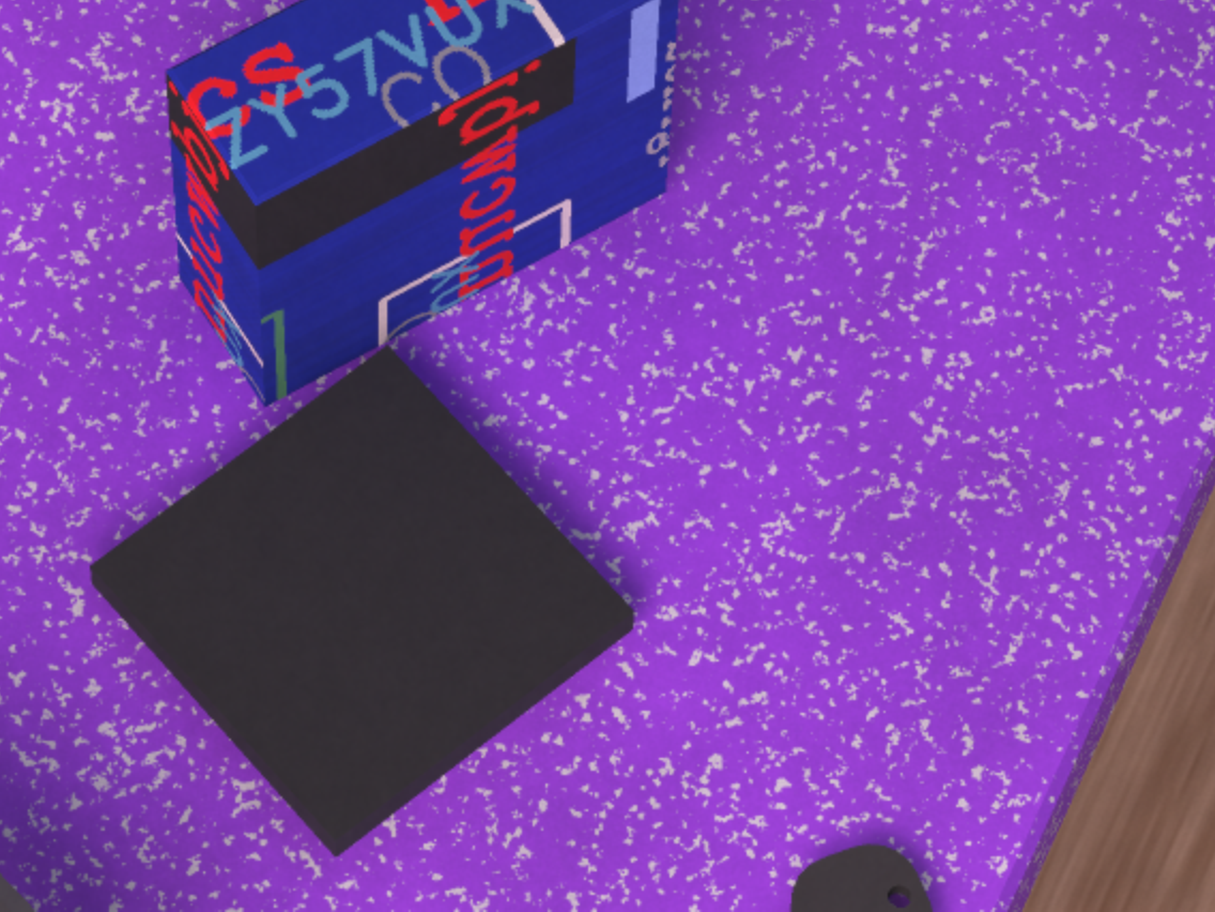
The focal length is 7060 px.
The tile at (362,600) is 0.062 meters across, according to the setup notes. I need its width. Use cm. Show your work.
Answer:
Actual size = 6.2 cm, as given
No estimate is needed, so the answer is 6.2 cm.
